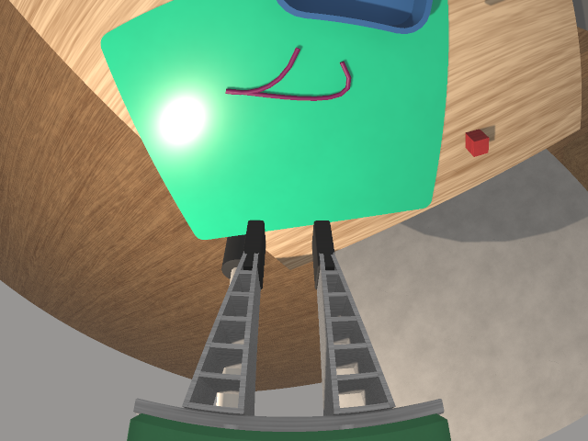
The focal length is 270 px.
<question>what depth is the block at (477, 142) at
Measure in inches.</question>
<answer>14.1 in.</answer>
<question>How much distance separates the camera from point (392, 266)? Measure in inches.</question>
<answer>26.1 in.</answer>
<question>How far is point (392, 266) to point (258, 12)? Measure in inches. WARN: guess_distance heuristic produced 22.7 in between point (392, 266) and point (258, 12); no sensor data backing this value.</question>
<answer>24.4 in.</answer>
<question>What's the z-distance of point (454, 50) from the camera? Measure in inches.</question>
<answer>11.3 in.</answer>
